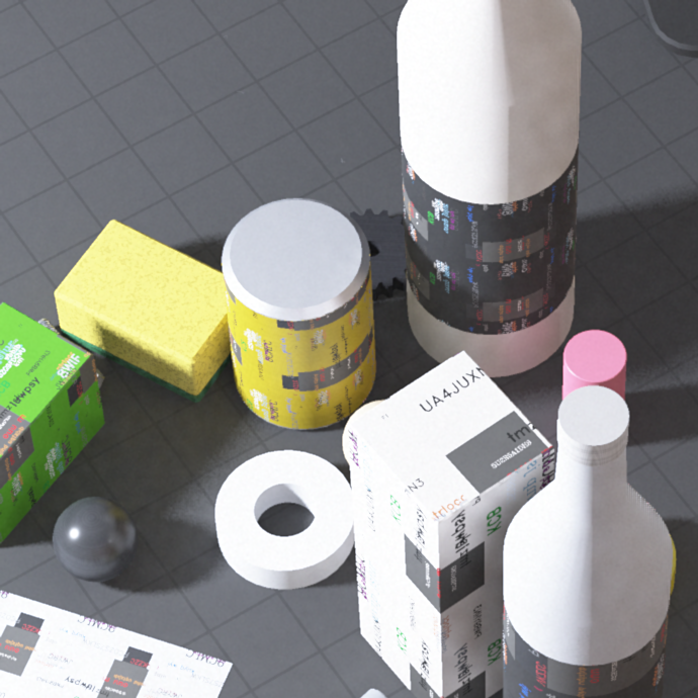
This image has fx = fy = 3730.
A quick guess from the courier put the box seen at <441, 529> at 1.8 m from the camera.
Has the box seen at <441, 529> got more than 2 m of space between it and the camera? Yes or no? no
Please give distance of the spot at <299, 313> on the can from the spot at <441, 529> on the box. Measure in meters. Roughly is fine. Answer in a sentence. From the spot at <299, 313> on the can to the spot at <441, 529> on the box it is 0.2 m.
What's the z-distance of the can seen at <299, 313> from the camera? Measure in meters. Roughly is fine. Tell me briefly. The can seen at <299, 313> sits 1.8 m from the camera.
